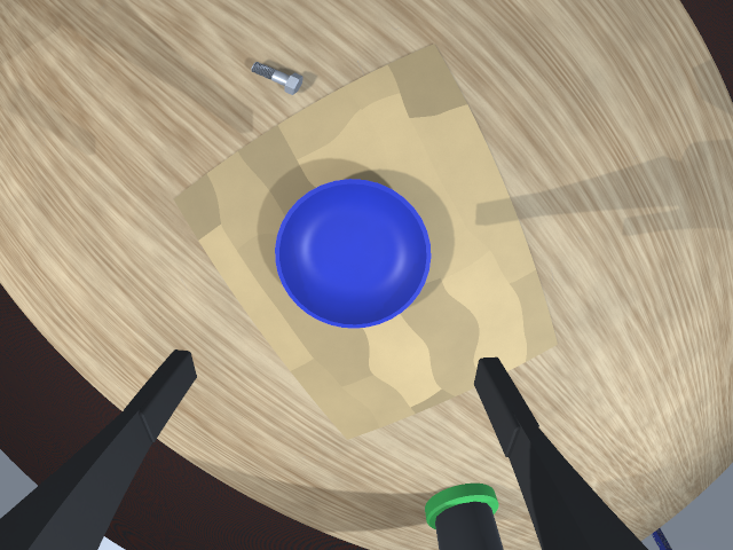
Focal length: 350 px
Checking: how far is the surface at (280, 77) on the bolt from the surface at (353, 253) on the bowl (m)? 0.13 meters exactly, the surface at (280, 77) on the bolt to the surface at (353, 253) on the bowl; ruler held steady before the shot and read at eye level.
0.13 meters
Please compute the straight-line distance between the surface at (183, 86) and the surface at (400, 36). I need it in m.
0.16 meters
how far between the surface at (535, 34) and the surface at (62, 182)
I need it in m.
0.41 meters
